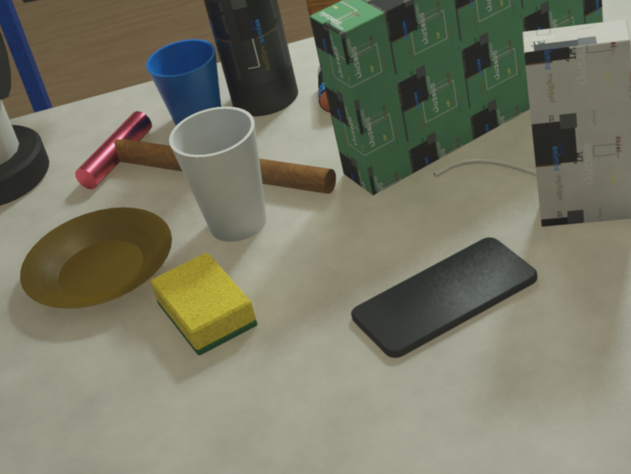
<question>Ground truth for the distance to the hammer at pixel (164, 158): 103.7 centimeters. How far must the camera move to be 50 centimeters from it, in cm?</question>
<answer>53.7 centimeters</answer>
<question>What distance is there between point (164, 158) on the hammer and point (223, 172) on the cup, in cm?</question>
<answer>roughly 14.4 centimeters</answer>
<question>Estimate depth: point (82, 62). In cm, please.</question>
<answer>roughly 284.5 centimeters</answer>
